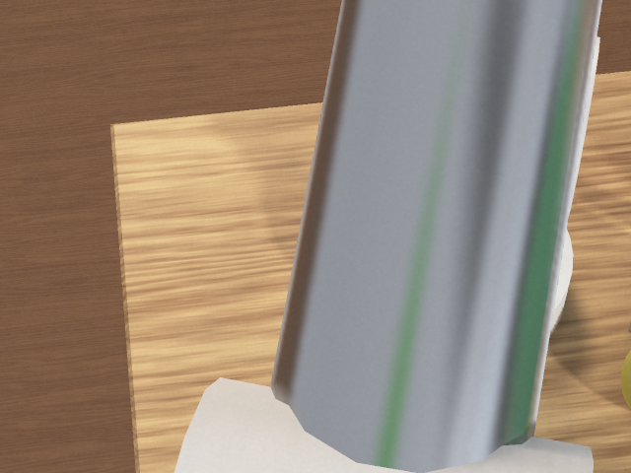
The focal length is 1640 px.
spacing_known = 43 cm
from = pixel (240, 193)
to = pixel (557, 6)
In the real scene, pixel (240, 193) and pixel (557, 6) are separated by 43 cm, point to point.
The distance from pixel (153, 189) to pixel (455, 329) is 45.1 cm.
